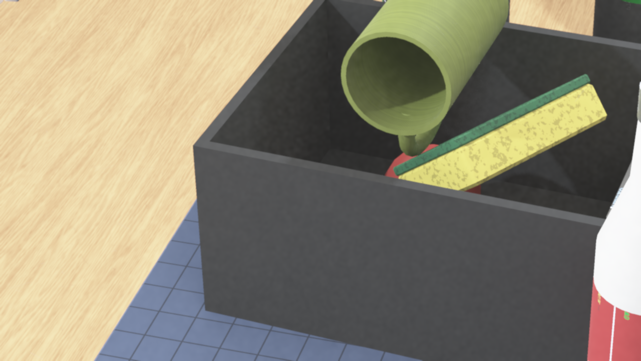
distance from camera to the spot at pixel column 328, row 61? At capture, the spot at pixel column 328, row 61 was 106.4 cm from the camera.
The spot at pixel column 328, row 61 is at a depth of 106.4 cm.
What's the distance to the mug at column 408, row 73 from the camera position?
Seen from the camera, the mug at column 408, row 73 lies at a depth of 95.7 cm.
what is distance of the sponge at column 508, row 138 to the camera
The distance from the camera to the sponge at column 508, row 138 is 92.4 cm.
